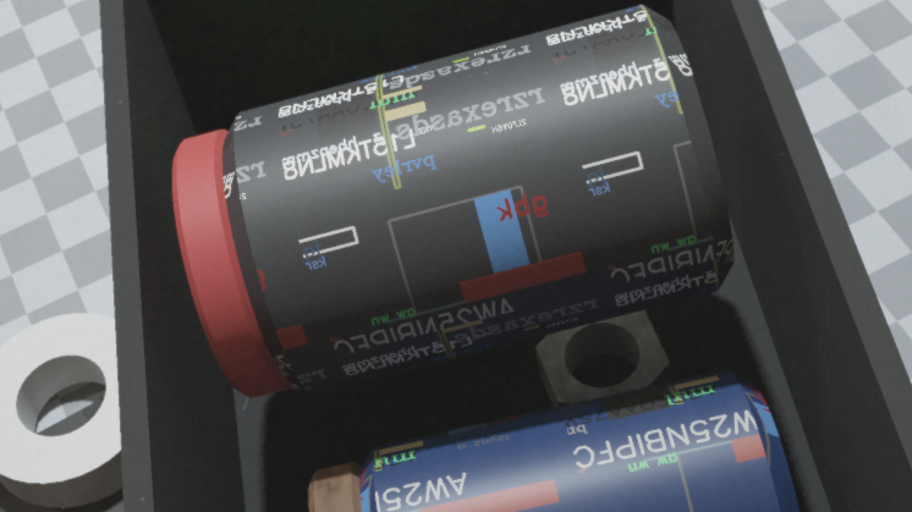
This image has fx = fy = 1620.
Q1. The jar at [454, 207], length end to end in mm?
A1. Probably 146 mm.

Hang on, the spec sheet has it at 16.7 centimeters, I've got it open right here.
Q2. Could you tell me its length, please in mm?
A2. 167 mm.

